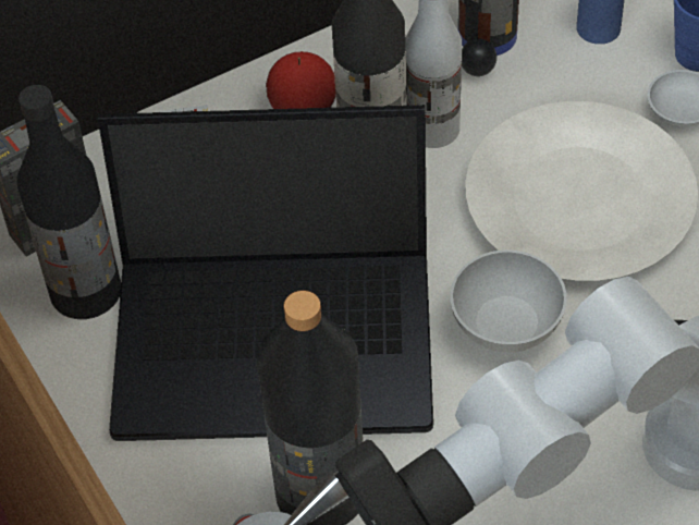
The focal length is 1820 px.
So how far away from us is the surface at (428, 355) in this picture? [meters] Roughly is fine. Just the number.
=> 1.8
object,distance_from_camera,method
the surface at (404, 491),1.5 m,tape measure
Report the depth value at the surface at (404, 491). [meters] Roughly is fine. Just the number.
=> 1.5
